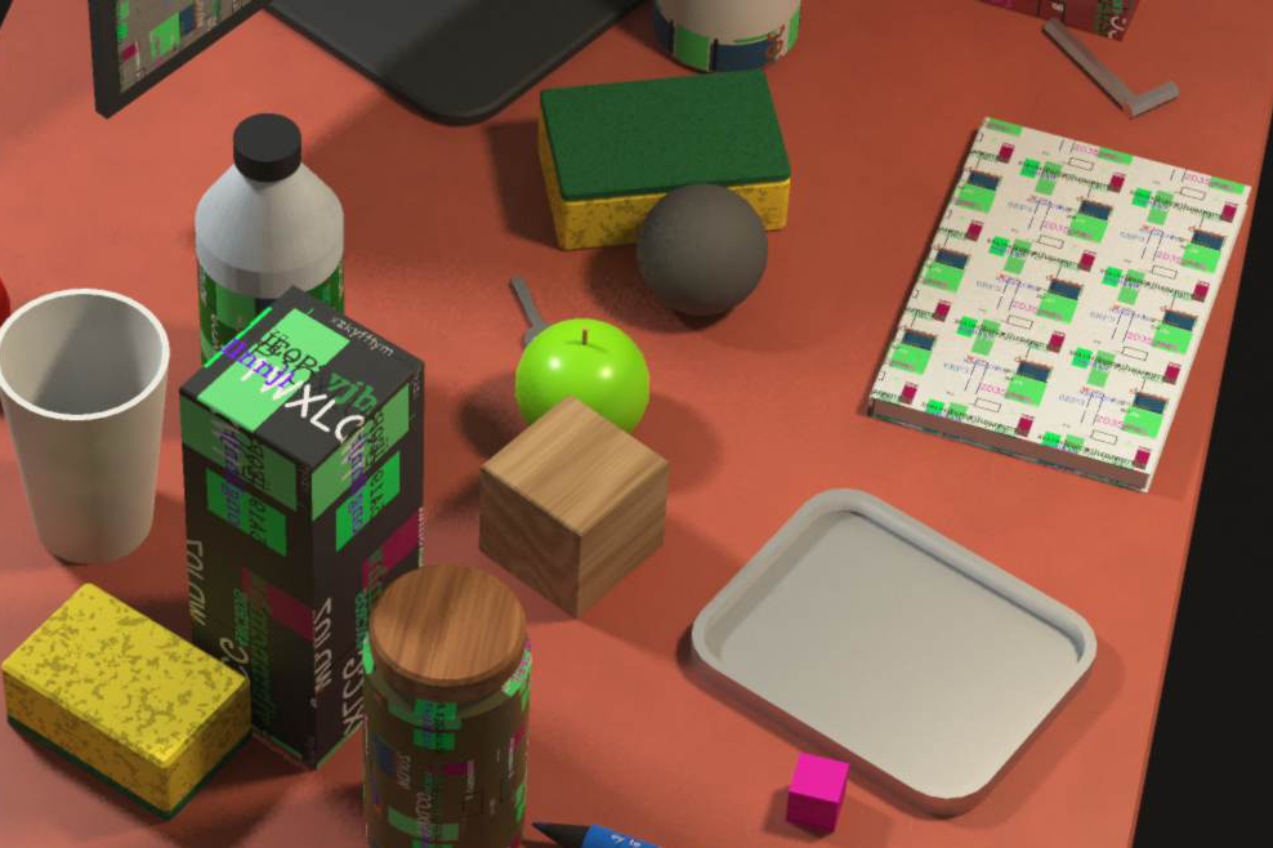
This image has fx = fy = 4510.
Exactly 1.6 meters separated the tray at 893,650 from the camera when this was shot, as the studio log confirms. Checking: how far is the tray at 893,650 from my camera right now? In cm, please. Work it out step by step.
Depth = 160.0 cm (from the question)
No estimate is needed, so the answer is 160.0 cm.
